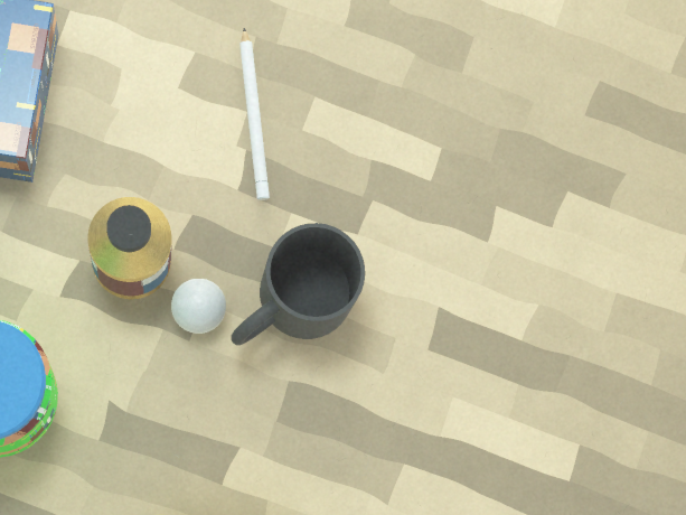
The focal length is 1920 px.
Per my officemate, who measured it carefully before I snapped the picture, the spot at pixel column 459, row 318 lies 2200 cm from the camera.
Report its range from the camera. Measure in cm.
About 142 cm, going by the photo. Is 2200 cm a typo?
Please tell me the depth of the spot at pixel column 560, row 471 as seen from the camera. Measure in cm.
141 cm
